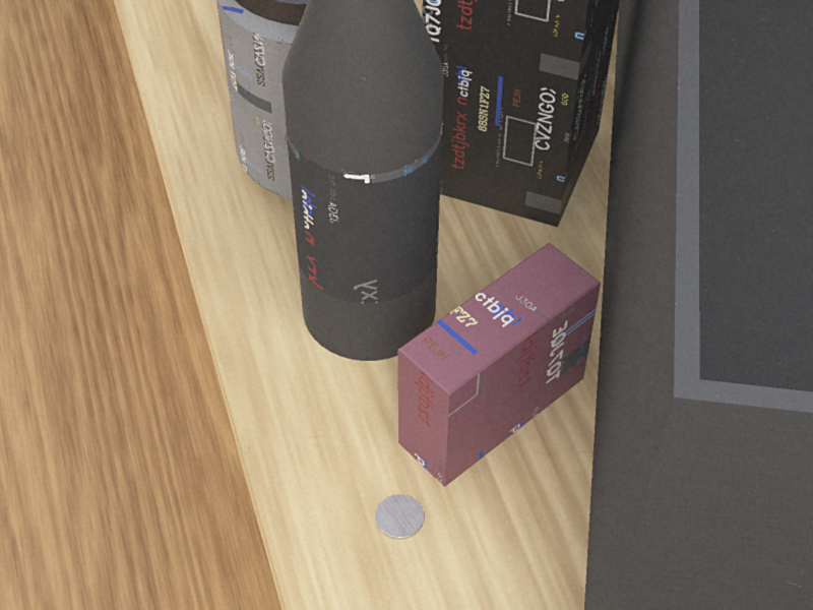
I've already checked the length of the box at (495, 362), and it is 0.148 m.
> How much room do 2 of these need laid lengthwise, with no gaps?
That comes to 0.296 m.
